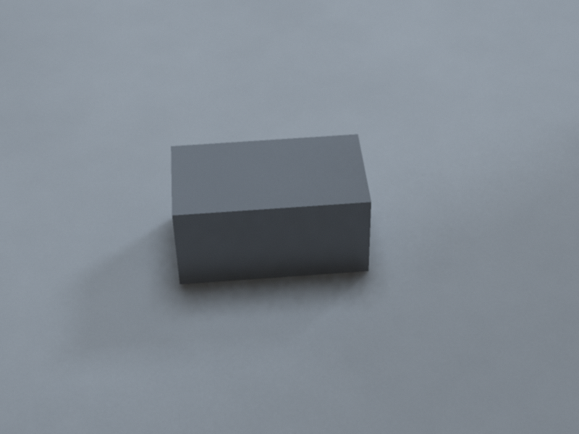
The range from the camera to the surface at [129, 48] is 474 mm.
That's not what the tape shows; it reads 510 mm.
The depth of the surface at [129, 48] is 510 mm.
